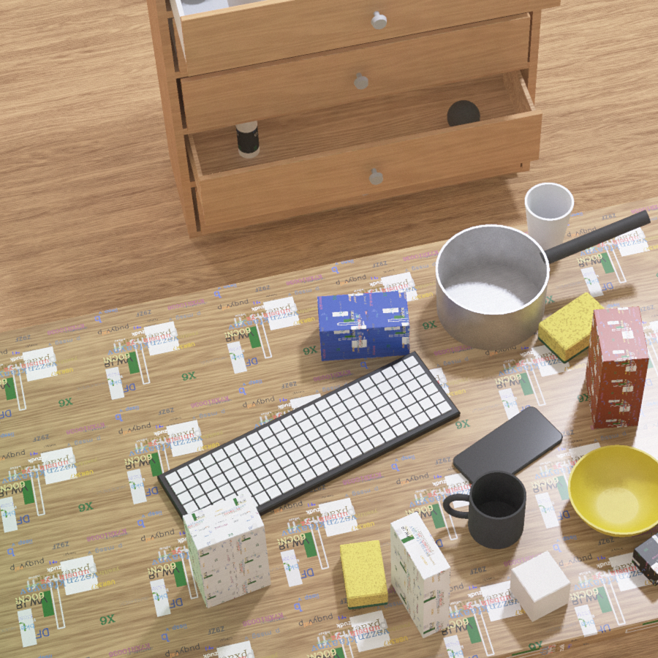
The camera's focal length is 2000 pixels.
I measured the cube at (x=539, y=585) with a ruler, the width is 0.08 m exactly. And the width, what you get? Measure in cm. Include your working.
True span = 8.0 cm (as stated)
There's nothing to calculate: the width is 8.0 cm.
